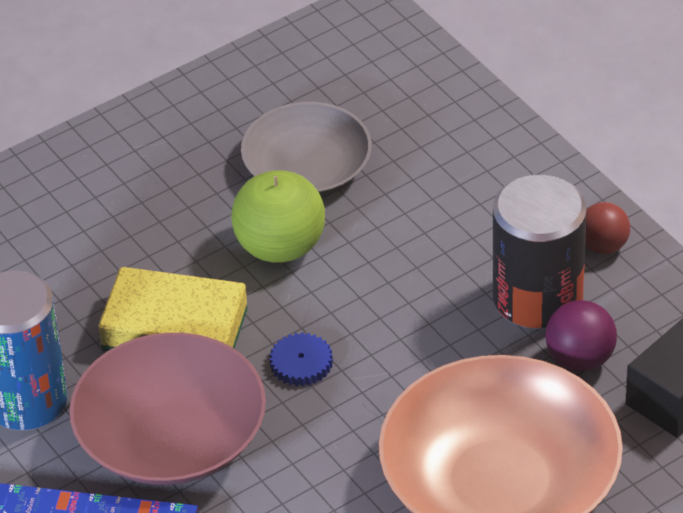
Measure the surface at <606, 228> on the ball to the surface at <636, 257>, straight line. 0.05 m.
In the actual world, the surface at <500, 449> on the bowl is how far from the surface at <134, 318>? 0.32 m.
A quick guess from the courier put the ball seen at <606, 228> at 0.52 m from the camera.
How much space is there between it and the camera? 2.42 m.
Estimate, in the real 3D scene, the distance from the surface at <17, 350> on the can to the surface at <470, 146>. 0.49 m.
